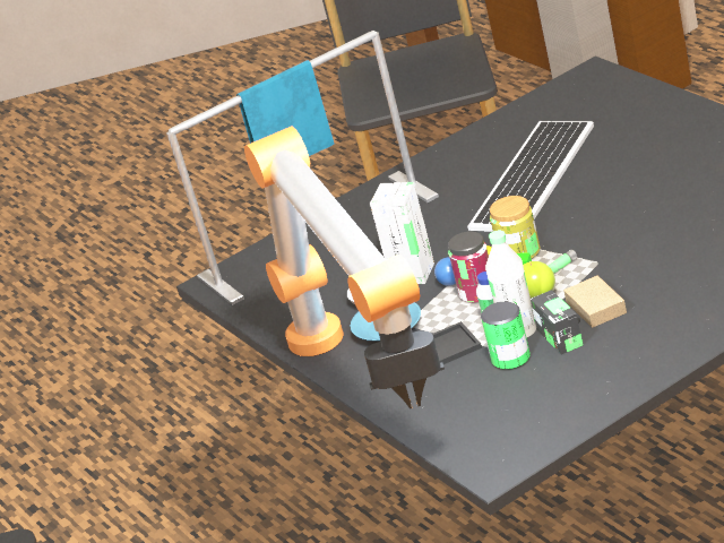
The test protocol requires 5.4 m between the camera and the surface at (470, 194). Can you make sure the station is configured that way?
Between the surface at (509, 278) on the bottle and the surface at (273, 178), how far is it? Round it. About 0.5 m.
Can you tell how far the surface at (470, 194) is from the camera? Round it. About 4.3 m.
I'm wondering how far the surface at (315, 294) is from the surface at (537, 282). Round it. About 0.4 m.
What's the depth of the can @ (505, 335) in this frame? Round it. About 3.6 m.
